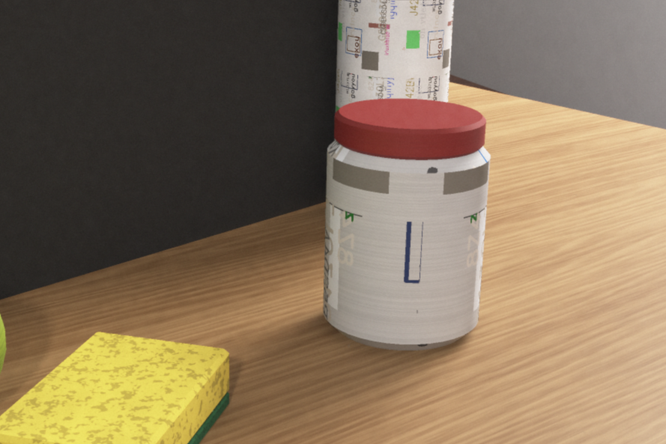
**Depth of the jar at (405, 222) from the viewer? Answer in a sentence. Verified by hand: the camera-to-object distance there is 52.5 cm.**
Measured from the camera, the jar at (405, 222) is 52.5 cm away.

